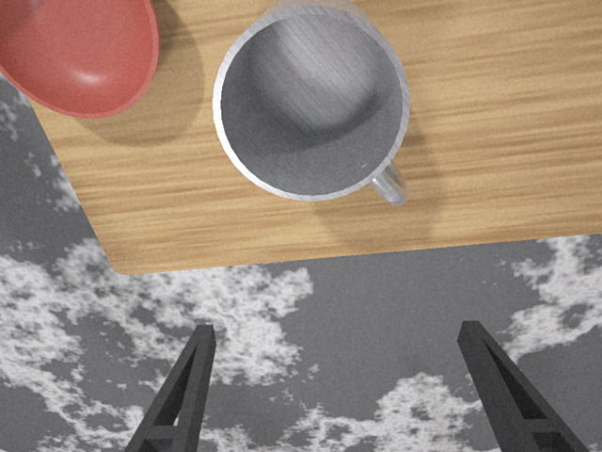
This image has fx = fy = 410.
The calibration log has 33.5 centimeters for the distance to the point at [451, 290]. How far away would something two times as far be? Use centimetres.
67 centimeters

